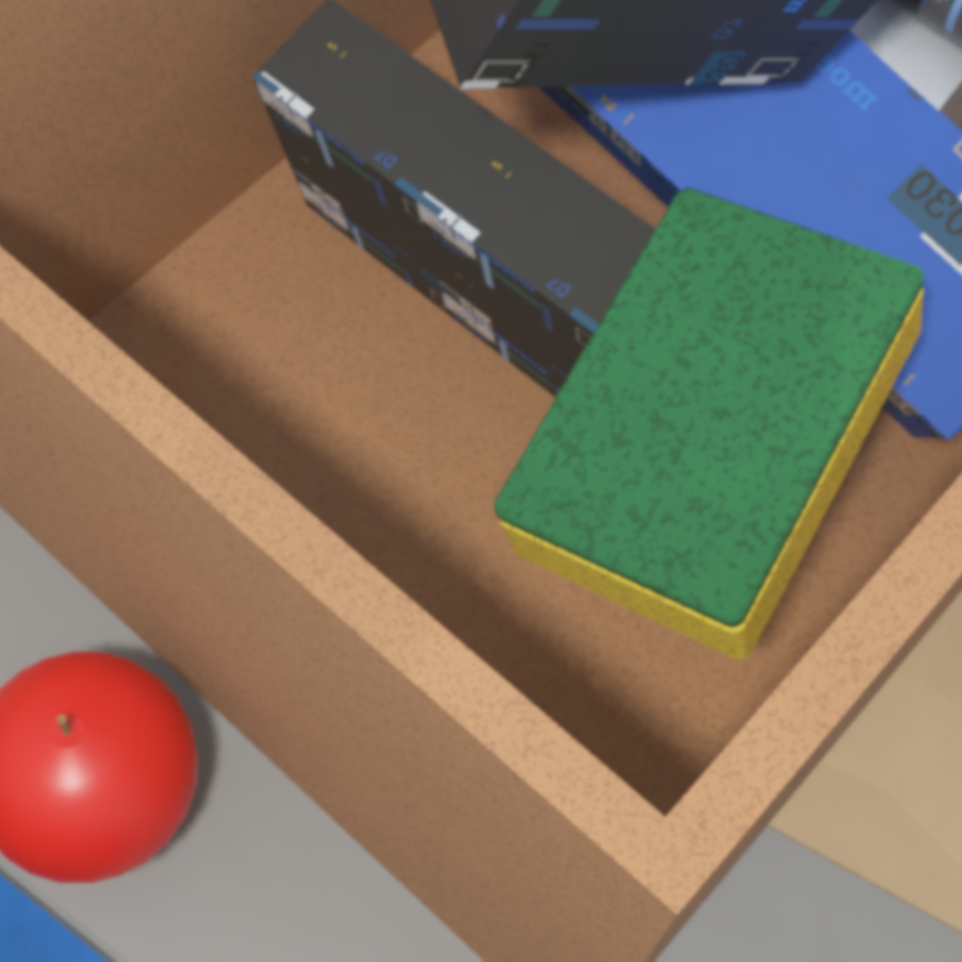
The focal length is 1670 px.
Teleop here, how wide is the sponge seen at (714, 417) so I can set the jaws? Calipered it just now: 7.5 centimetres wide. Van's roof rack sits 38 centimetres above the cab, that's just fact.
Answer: 7.5 centimetres.
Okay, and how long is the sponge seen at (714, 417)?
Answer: 11.3 centimetres.
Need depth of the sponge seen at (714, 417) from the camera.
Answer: 43.4 centimetres.
